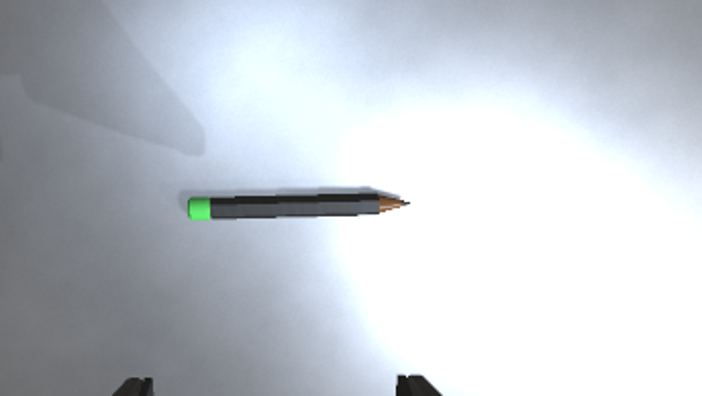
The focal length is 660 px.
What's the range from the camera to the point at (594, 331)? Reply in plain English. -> Roughly 299 mm.
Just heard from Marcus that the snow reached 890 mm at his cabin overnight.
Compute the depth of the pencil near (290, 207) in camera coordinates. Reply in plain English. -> About 256 mm.
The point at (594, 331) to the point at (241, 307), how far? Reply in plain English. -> Looks like 151 mm.
